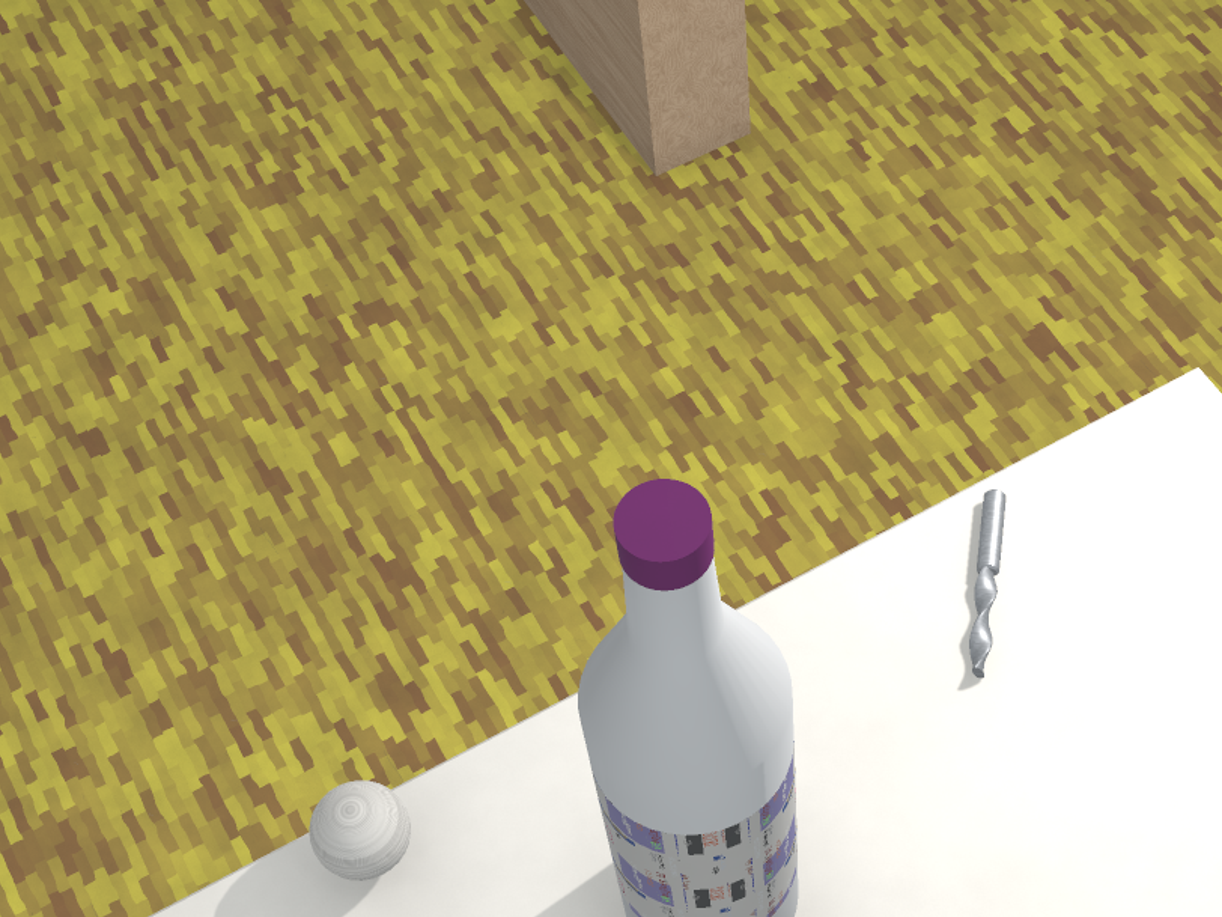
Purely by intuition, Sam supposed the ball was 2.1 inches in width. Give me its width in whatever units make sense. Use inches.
1.6 inches
